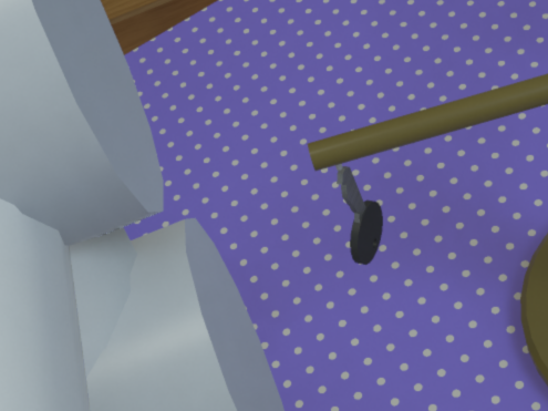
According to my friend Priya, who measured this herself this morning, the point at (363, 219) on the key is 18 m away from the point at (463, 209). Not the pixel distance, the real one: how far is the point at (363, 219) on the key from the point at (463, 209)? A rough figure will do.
That 18 m doesn't fit this picture. I'd estimate 18 centimetres.
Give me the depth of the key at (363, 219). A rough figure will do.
About 42 centimetres.
